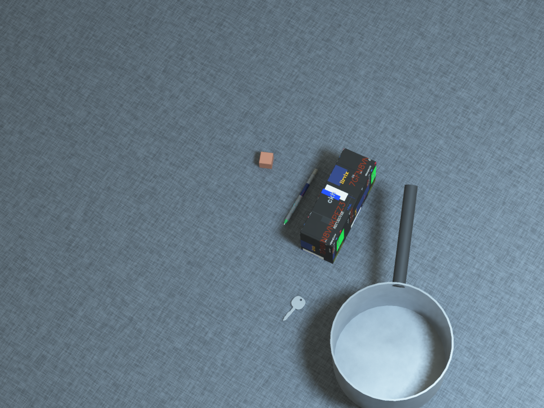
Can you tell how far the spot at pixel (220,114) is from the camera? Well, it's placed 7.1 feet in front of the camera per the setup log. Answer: 7.1 feet, going by the figure you gave.
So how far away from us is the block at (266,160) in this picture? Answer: It's 6.9 feet away.
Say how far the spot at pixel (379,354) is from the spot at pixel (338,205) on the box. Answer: 0.7 feet
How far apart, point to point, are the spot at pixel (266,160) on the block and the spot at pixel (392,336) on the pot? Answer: 1.1 feet
